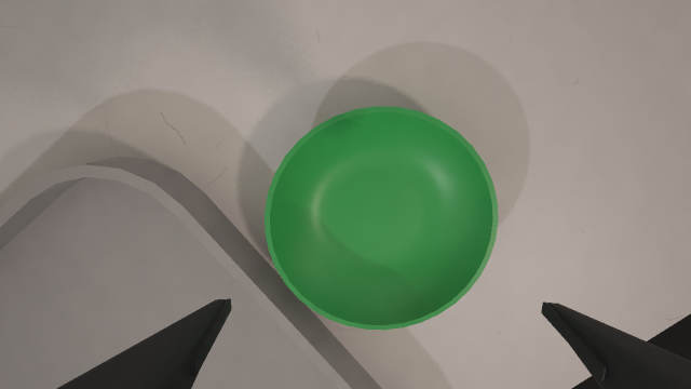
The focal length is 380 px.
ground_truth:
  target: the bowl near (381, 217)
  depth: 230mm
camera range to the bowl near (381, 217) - 230mm.
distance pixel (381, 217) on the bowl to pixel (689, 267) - 200mm.
